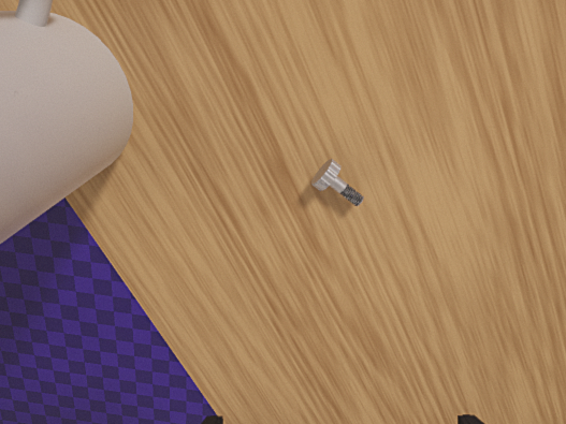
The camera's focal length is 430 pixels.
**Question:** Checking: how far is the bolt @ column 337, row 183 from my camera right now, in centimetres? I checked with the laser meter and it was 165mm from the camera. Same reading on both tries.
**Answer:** 16.5 cm

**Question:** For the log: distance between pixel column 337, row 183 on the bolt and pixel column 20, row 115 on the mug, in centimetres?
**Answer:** 10.5 cm

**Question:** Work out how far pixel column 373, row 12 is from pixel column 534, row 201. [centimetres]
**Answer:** 9.7 cm

